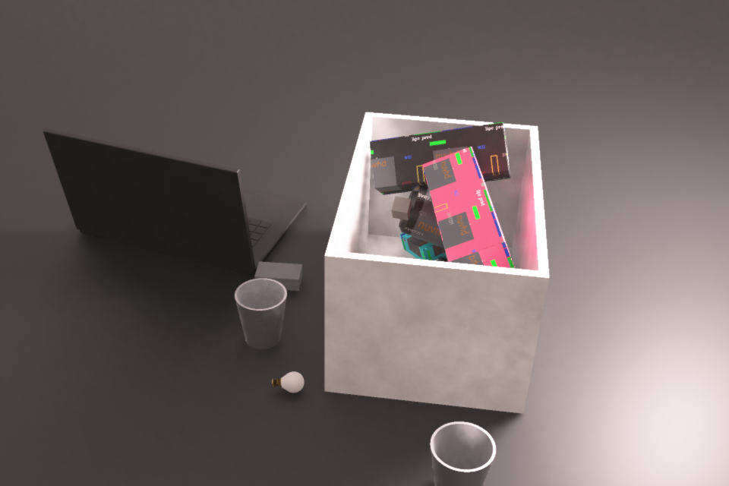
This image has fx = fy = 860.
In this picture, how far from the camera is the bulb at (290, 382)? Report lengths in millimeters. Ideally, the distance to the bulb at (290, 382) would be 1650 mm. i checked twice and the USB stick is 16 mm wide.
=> 1117
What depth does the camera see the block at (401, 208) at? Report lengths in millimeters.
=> 1189
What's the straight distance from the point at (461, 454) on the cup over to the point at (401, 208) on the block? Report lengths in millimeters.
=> 349
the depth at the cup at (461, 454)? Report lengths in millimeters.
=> 1013
